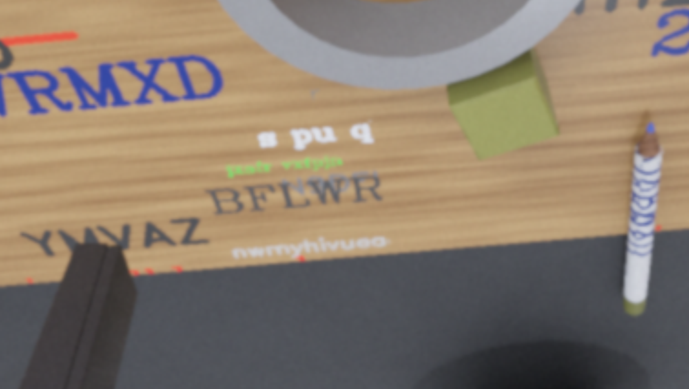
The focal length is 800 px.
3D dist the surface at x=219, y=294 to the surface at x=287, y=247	4.8 cm
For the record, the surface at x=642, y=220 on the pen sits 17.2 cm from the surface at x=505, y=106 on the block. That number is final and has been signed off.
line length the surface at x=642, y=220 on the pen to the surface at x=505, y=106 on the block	17.2 cm
